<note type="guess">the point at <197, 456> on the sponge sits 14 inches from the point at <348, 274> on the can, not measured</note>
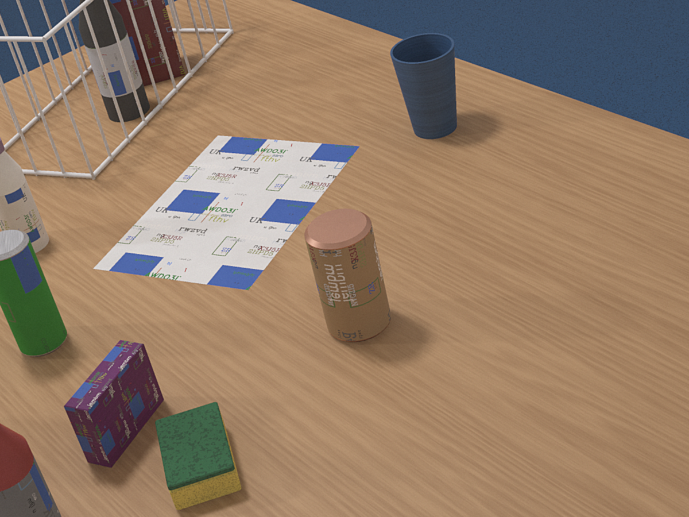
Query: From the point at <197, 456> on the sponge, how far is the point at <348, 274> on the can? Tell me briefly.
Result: About 8.9 inches apart.
